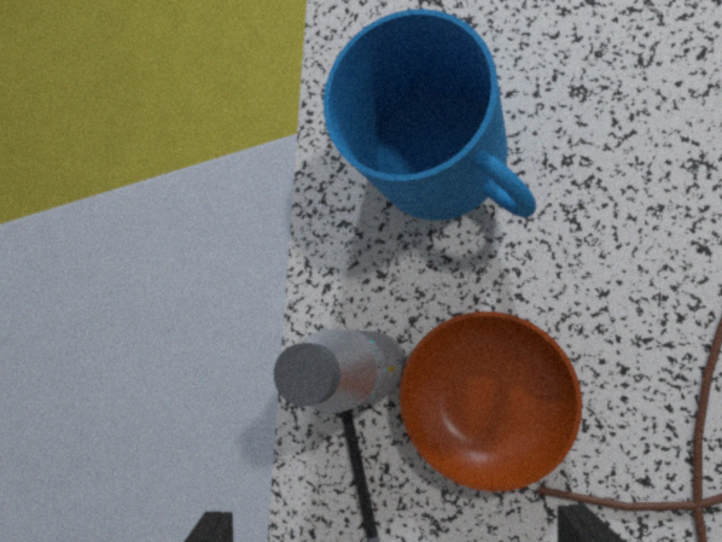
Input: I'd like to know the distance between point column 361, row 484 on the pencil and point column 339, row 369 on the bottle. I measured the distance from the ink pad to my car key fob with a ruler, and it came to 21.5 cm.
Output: 14.2 cm.
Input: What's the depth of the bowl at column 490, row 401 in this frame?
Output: 39.3 cm.
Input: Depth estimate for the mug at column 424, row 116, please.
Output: 42.5 cm.
